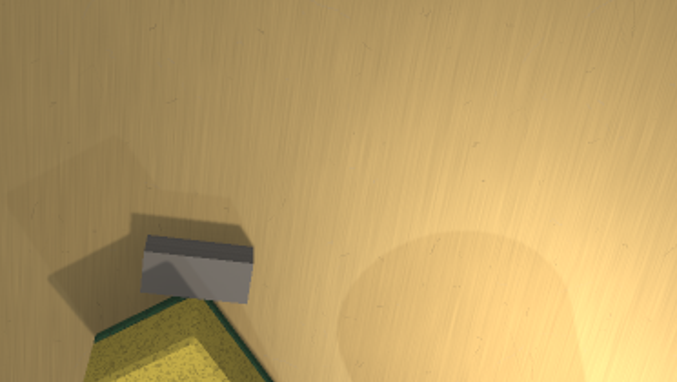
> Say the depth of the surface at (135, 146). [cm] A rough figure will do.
About 35 centimetres.
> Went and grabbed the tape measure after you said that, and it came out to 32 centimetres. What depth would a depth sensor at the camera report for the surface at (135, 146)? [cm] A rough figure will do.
32 centimetres.
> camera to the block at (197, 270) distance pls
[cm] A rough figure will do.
That's 34 centimetres.
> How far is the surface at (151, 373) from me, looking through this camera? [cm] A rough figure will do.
33 centimetres.
